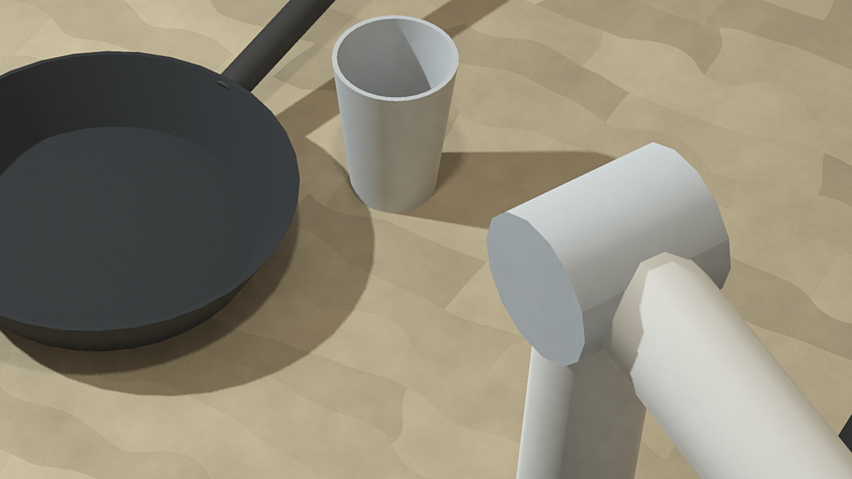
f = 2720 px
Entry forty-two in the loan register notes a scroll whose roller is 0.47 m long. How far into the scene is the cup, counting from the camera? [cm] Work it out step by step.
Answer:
Actual size: about 6.8 cm
Endpoints: (341, 121), (450, 105)
Size in pixels = sqrt((450 - 341)^2 + (121 - 105)^2) = 110 px
Distance from the camera = focal length * actual size / size in pixels = 2720 * 6.8 / 110 = 168.1 cm
